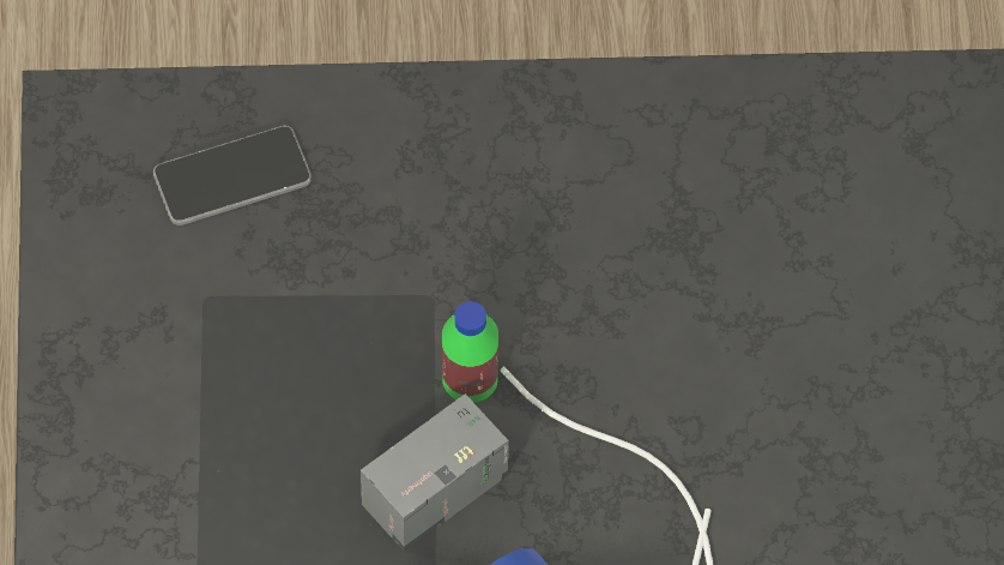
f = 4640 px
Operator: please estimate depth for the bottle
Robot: 4.37 meters
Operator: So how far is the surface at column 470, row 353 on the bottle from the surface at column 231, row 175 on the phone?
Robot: 0.35 meters
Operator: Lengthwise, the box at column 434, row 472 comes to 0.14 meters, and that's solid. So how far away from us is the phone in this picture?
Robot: 4.49 meters
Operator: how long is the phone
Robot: 0.14 meters
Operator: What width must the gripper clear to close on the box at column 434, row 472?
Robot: 0.09 meters
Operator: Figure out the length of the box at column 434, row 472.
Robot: 0.14 meters
